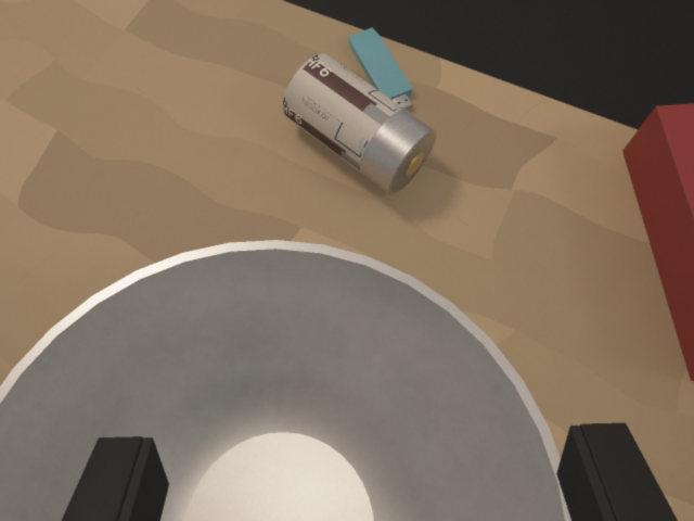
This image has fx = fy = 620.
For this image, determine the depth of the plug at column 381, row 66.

11.7 inches.

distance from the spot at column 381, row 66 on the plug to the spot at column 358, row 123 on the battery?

2.3 inches.

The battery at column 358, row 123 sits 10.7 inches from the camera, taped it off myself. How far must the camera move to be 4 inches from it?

6.7 inches.

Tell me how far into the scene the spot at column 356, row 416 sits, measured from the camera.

9.8 inches.

